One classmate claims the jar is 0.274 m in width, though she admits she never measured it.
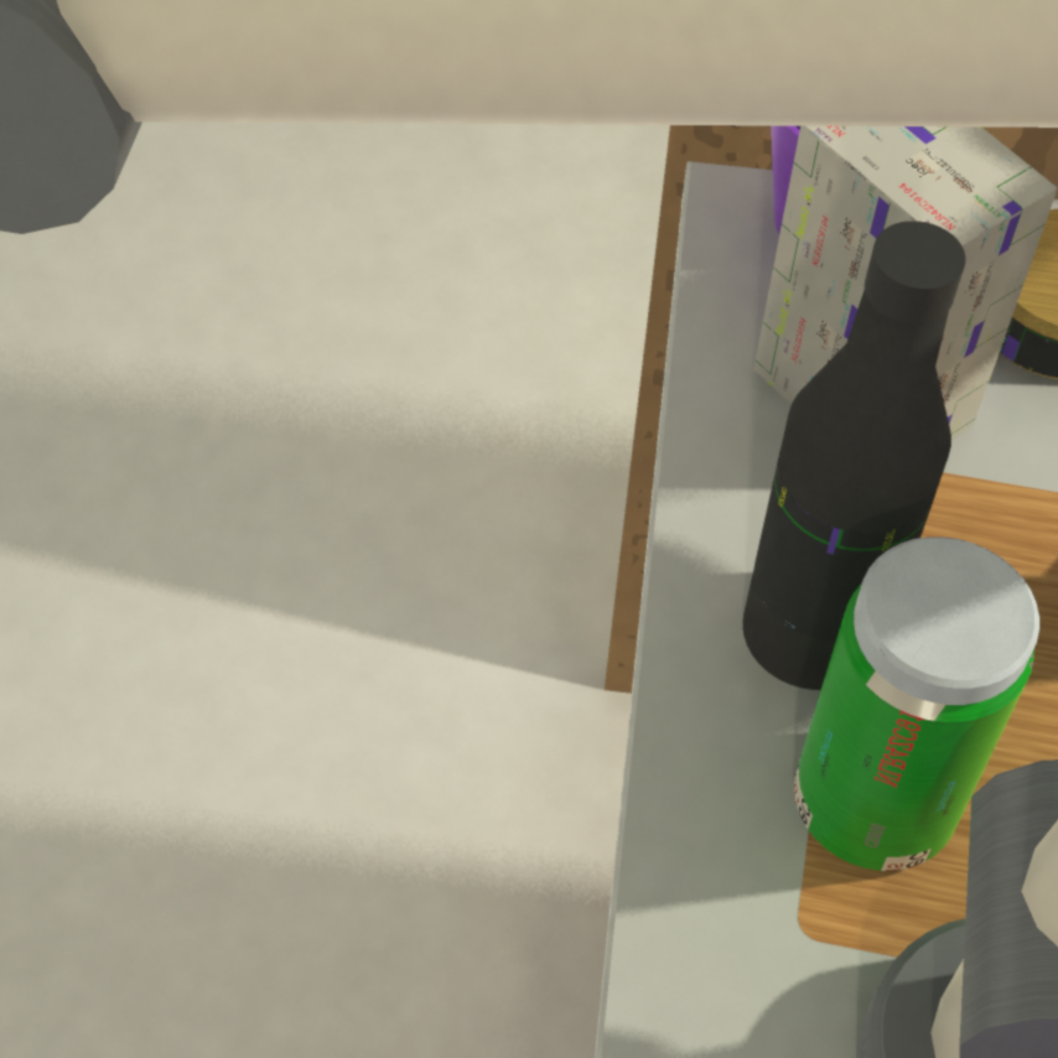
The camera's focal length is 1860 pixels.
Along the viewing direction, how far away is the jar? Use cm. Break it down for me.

Real span ≈ 6.3 cm
Endpoints: (829, 664), (996, 742)
Span in the image = √((996 − 829)² + (742 − 664)²) = 184 px
Distance from the camera = focal length × real span / span in the image = 1860 × 6.3 / 184 = 63.7 cm
